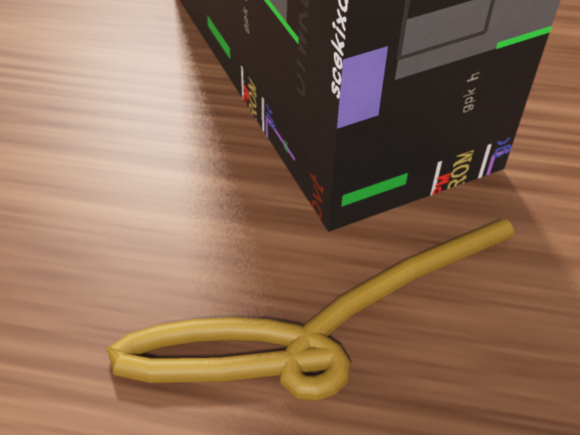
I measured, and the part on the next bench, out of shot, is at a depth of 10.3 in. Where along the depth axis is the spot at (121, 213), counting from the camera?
~9.3 in
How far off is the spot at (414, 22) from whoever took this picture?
~7.3 in
